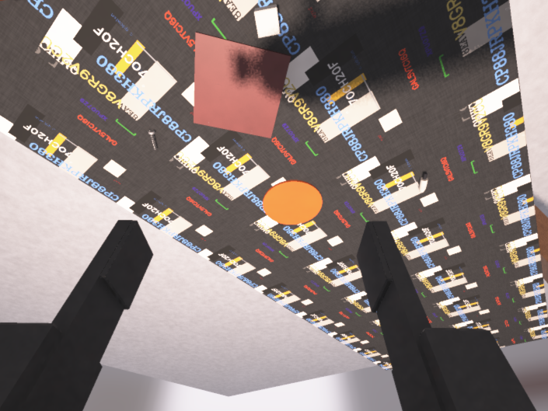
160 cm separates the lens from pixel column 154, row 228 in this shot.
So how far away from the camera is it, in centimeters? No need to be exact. 160 cm
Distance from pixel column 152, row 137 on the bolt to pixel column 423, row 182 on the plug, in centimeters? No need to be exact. 33 cm
